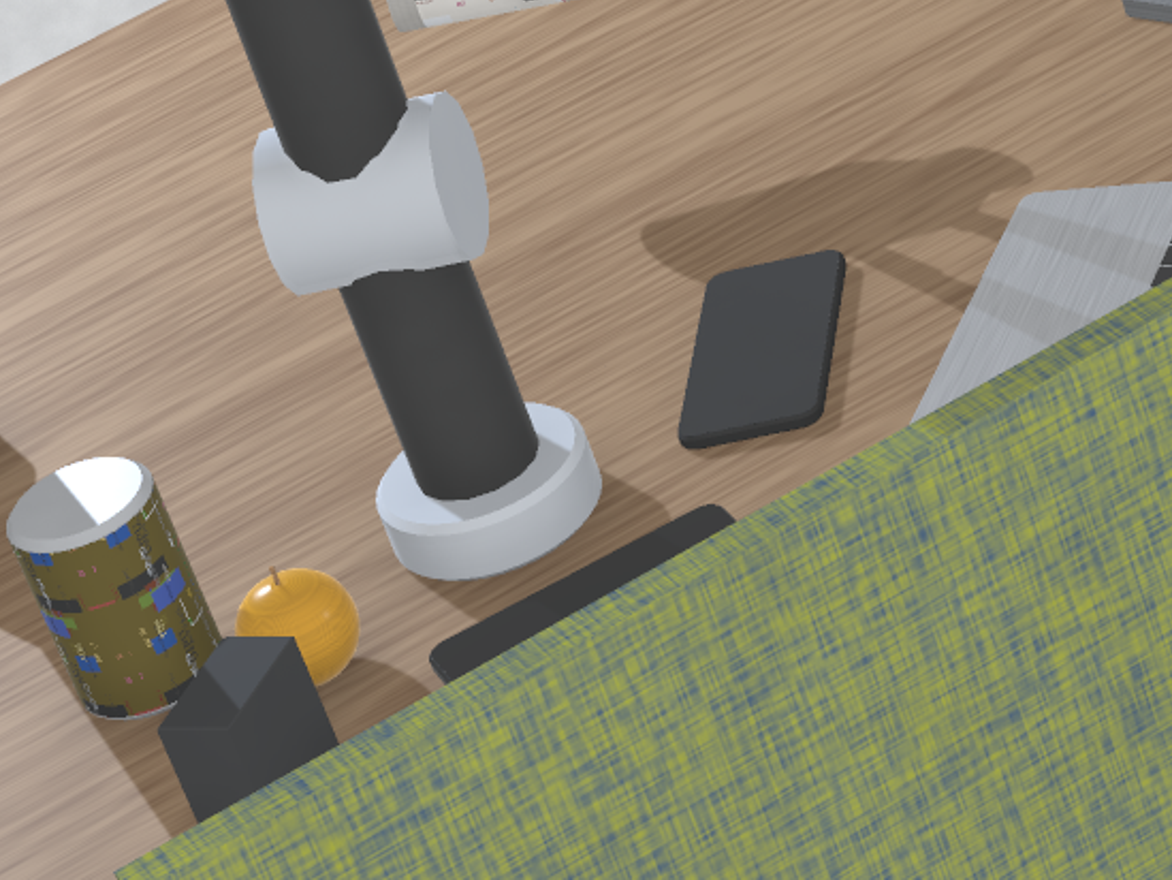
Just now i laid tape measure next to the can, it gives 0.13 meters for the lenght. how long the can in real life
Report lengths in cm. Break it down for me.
True size = 13.0 cm (from the question)
No estimate is needed, so the answer is 13.0 cm.
